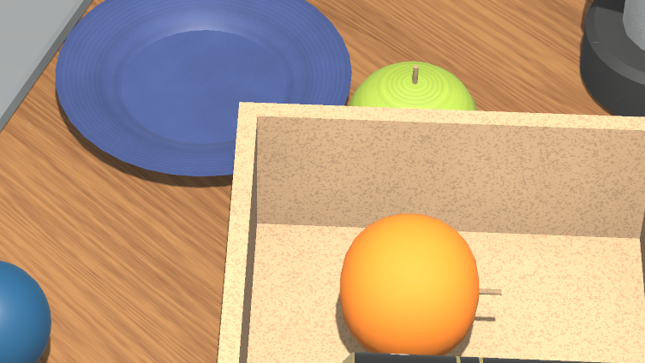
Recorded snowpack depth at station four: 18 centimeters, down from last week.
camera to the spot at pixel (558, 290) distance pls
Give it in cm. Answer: 109.5 centimetres
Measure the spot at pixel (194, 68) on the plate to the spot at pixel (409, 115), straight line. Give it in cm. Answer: 16.4 centimetres
